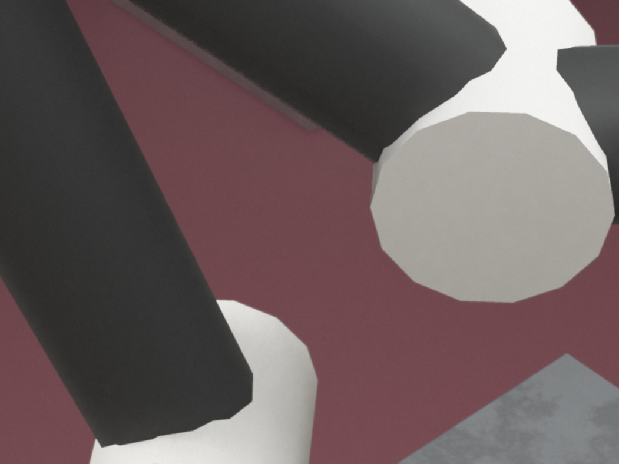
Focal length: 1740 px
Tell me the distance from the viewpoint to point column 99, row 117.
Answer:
548 mm
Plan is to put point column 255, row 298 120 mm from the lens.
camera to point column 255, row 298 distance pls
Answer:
2125 mm
